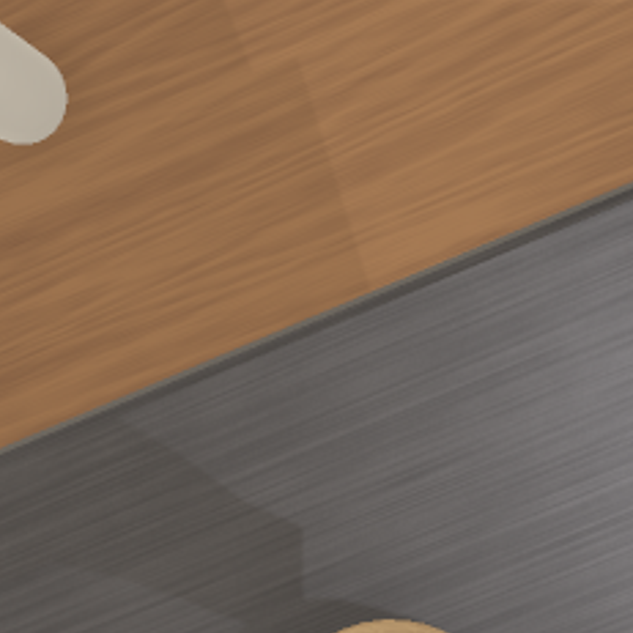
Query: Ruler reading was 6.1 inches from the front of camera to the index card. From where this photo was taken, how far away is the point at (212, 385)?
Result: 8.3 inches or so.
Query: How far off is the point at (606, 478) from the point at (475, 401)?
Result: I'd say 1.2 inches.
